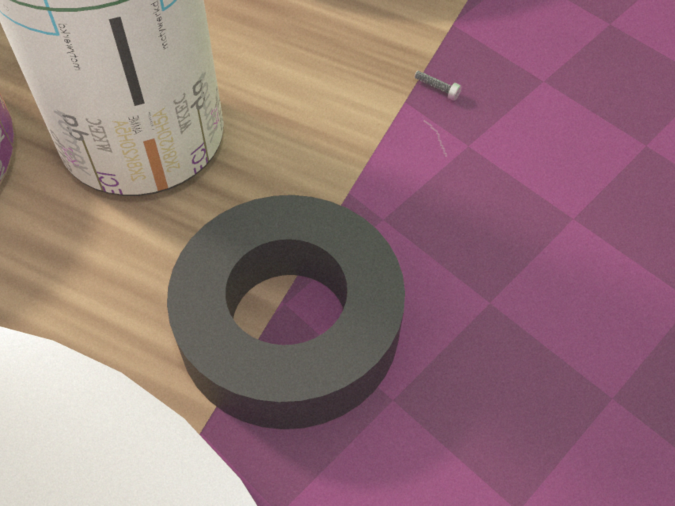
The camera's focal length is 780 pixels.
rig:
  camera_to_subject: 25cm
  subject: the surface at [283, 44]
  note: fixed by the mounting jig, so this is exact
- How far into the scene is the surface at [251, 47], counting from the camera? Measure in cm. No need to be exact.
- 25cm
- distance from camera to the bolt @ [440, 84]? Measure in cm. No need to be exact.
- 24cm
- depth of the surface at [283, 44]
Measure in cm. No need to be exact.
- 25cm
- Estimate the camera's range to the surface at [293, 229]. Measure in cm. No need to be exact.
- 19cm
